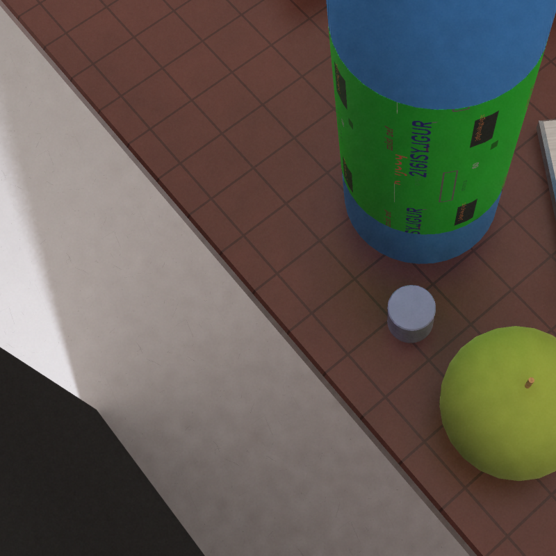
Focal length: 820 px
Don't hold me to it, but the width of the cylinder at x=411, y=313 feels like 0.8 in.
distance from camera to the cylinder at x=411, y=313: 16.5 in
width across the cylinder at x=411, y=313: 0.9 in
